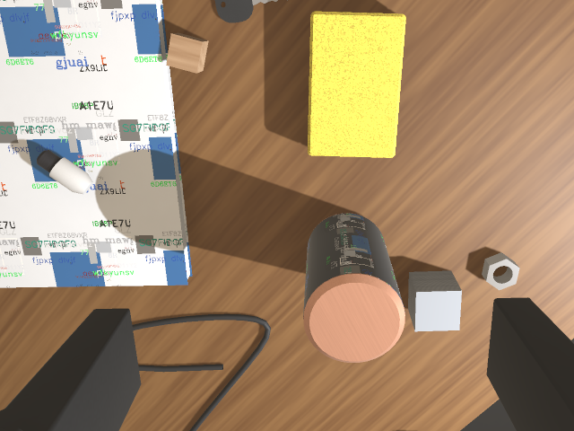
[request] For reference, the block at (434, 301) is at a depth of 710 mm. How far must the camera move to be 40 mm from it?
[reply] 670 mm.
